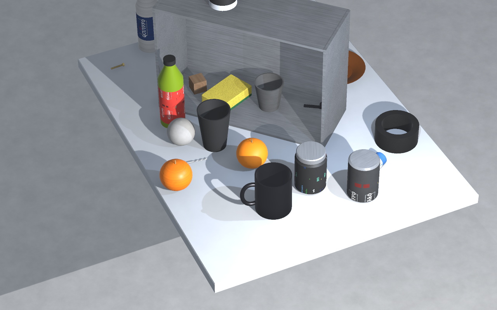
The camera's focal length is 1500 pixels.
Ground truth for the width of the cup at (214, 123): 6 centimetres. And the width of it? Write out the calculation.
Real size = 6.0 cm (given)
So the width is 6.0 cm.
